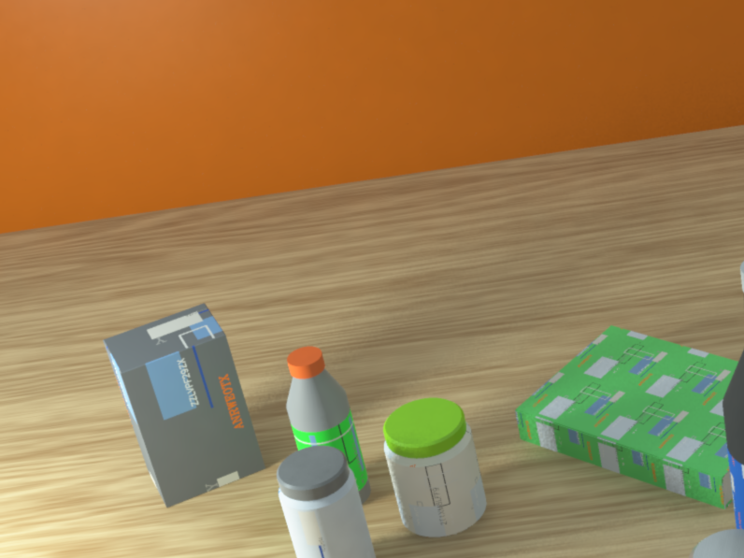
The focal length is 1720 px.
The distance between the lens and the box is 1.52 m.
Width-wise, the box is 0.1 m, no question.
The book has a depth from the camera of 1.53 m.
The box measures 0.1 m across.
